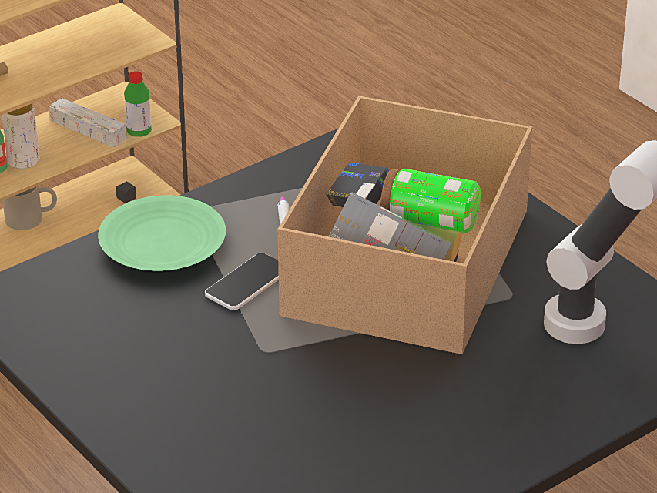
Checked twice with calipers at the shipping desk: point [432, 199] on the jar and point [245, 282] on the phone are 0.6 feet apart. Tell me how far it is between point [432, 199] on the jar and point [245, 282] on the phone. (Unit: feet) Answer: 0.6 feet
